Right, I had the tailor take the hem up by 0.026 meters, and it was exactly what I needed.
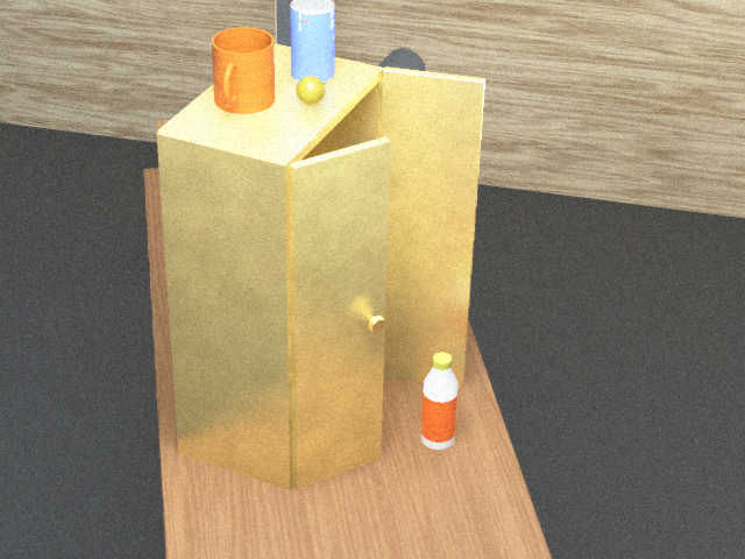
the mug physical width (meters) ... 0.09
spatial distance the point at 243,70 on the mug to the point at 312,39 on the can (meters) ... 0.13
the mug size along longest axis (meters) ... 0.13
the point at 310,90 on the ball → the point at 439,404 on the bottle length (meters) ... 0.58
